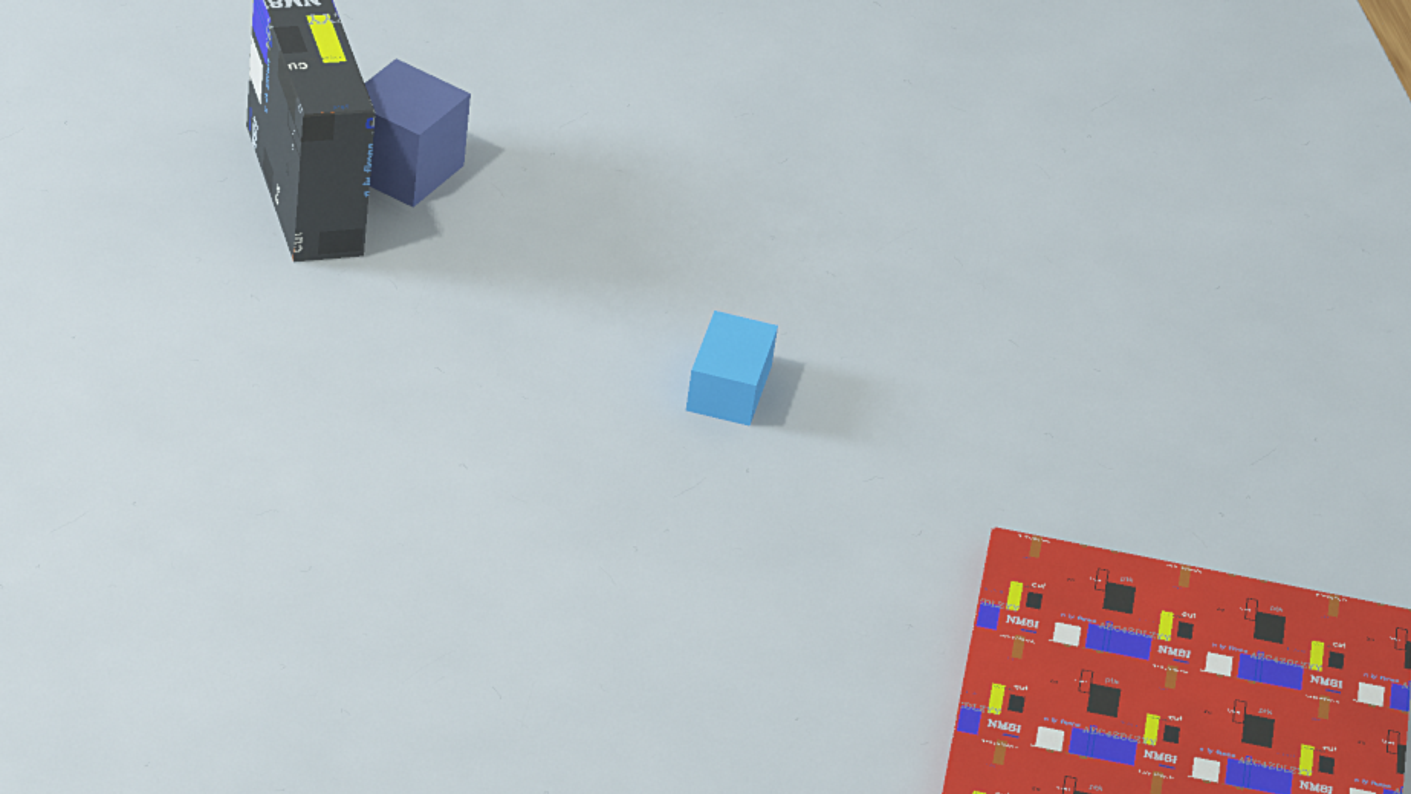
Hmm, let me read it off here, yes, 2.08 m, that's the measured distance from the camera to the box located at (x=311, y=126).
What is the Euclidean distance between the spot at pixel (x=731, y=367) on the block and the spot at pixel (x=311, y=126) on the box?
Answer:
0.22 m
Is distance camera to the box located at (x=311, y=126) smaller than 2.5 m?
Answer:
yes
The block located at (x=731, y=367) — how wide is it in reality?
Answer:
0.03 m
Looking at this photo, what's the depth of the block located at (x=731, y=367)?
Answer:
2.08 m
